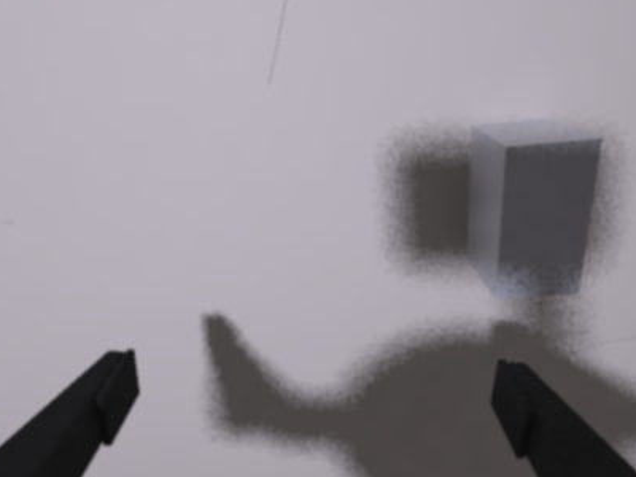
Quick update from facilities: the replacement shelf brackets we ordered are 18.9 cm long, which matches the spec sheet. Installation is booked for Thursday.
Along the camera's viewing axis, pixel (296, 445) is 18.5 cm out.
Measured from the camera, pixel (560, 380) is 17.3 cm away.
